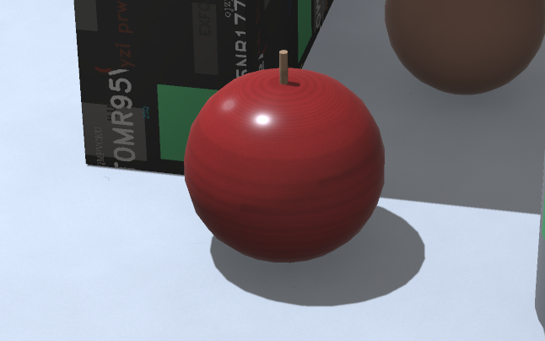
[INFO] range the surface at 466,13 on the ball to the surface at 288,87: 0.1 meters
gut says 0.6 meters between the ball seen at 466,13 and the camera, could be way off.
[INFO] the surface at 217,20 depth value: 0.61 meters
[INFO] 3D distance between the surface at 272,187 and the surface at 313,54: 0.16 meters
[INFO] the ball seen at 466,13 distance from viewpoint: 0.65 meters
